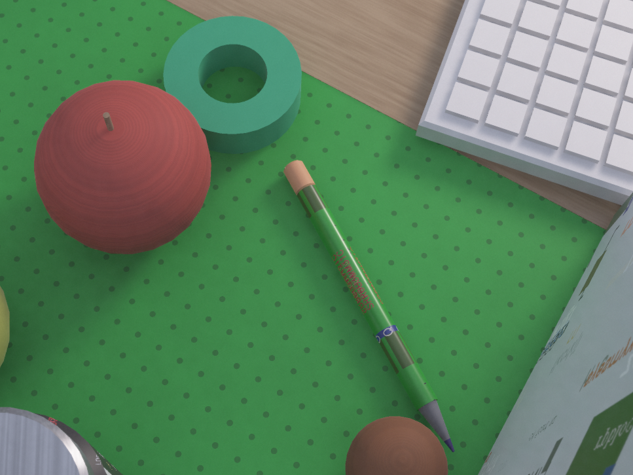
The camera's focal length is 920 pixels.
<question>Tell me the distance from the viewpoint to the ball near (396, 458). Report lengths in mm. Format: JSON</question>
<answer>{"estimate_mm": 340}</answer>
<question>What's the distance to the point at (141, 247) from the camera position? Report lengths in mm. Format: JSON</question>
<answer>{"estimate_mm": 378}</answer>
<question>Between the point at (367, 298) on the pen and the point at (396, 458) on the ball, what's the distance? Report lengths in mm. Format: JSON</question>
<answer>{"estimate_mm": 79}</answer>
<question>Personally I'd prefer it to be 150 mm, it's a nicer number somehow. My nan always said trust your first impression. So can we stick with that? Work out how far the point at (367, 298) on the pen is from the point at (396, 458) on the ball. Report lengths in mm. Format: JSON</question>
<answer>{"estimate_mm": 79}</answer>
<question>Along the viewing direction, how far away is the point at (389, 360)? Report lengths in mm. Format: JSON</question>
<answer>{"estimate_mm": 391}</answer>
